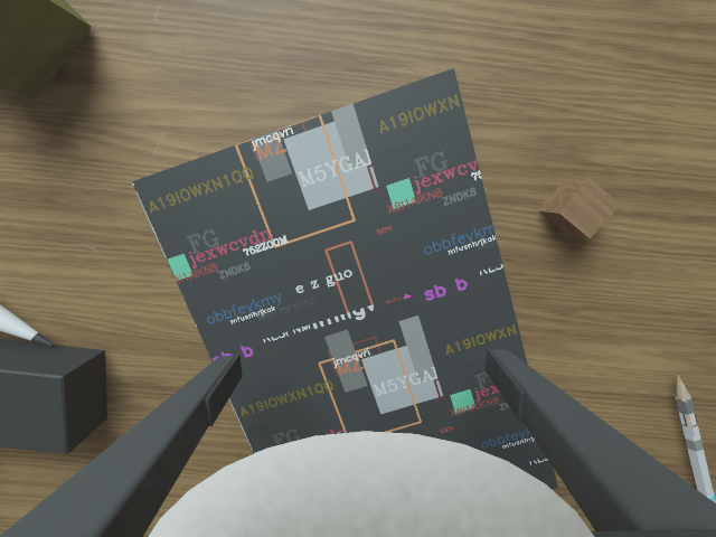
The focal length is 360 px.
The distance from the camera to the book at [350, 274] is 16.9 centimeters.
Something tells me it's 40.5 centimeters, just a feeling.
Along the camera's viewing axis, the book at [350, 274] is 16.9 centimeters out.
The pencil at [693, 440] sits 19.2 centimeters from the camera.
